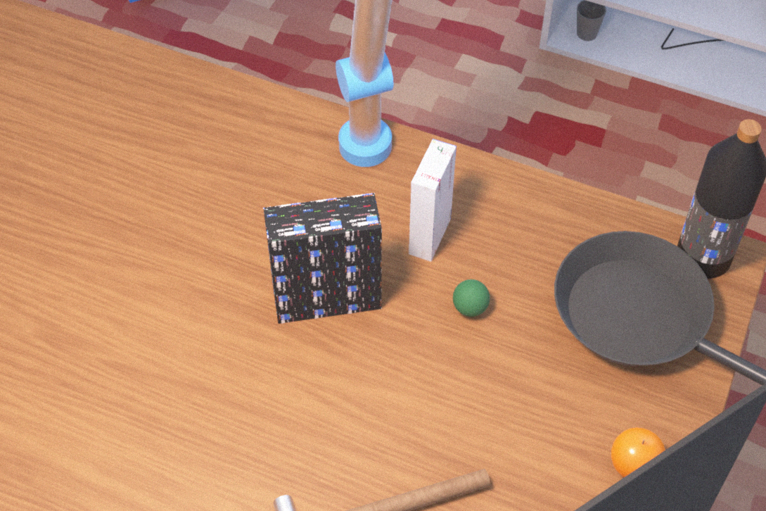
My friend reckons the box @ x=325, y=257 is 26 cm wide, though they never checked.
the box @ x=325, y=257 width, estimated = 16 cm.
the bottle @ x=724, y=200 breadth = 8 cm.
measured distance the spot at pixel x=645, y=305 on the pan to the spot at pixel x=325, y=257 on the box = 51 cm.
